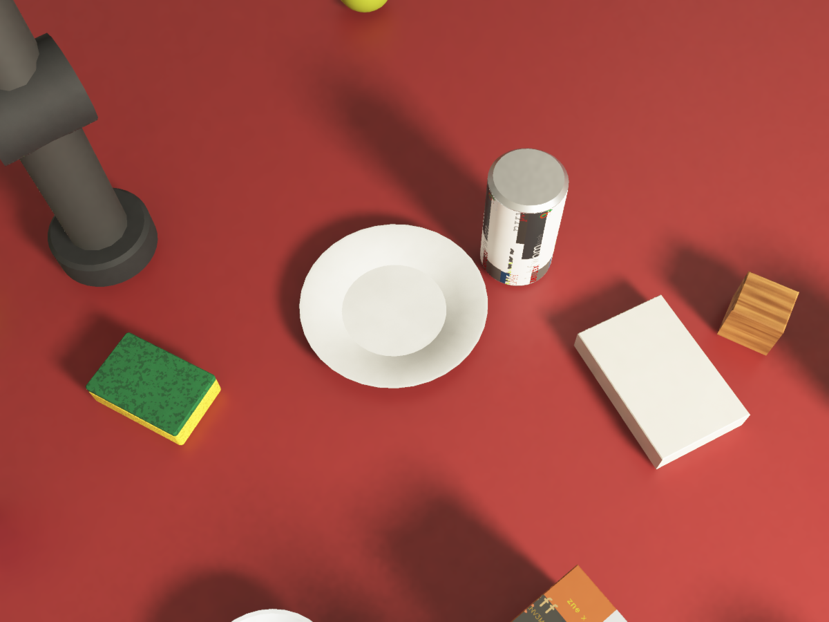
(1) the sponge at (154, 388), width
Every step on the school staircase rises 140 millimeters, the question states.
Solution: For the sponge at (154, 388), the width is 63 millimeters.
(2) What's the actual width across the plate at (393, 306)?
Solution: The plate at (393, 306) has a width of 166 millimeters.
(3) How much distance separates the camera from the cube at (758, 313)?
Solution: The cube at (758, 313) has a depth from the camera of 738 millimeters.
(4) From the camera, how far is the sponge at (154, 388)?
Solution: The distance between the lens and the sponge at (154, 388) is 730 millimeters.
